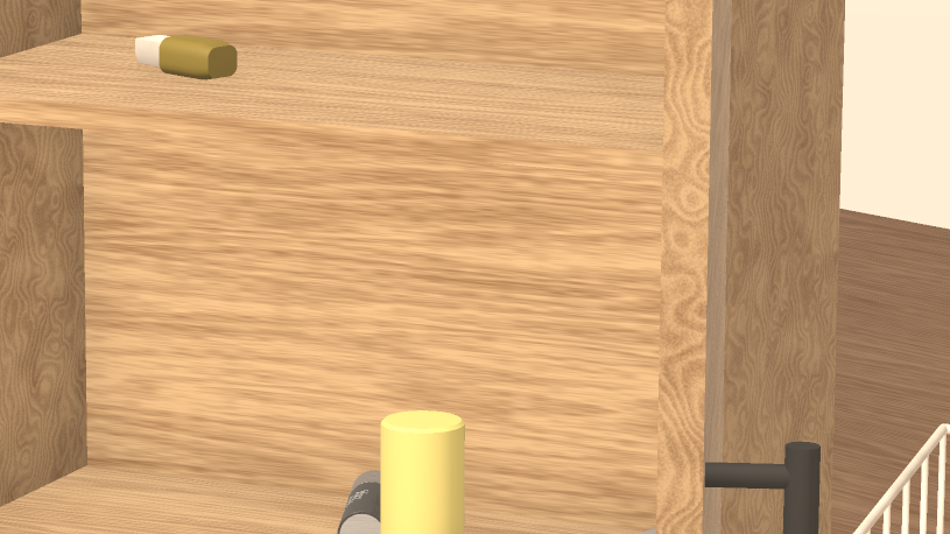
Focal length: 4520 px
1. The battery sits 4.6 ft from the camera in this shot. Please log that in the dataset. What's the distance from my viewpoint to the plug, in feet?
4.6 ft
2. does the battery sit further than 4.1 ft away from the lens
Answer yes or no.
yes
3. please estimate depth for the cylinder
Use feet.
4.4 ft
